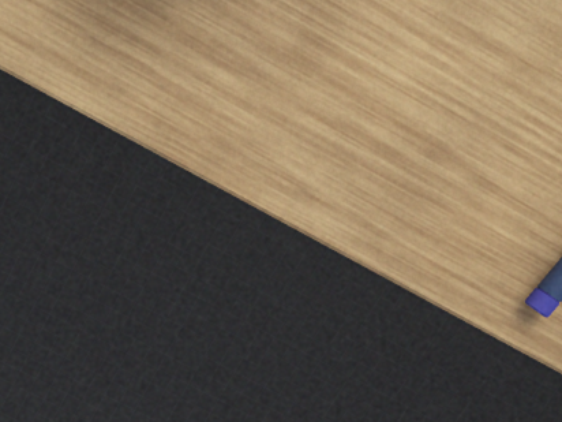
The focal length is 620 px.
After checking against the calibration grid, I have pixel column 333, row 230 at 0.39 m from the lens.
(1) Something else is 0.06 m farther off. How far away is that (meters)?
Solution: 0.45 m
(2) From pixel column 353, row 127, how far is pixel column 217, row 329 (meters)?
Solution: 1.23 m
